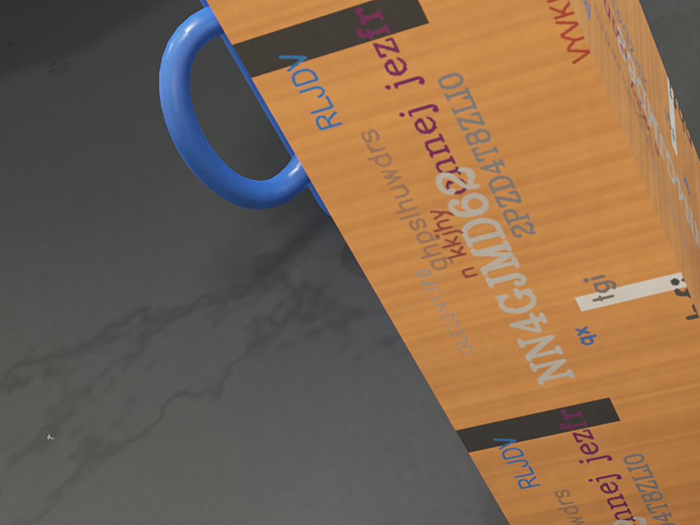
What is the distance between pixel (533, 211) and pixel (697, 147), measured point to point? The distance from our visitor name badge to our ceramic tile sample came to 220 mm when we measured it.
~195 mm
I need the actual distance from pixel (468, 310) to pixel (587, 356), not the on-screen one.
~31 mm
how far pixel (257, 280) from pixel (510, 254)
~229 mm
